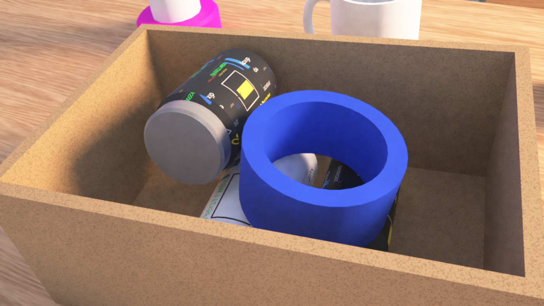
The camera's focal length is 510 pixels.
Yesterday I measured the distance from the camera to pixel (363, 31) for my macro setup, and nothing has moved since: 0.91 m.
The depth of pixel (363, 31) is 0.91 m.
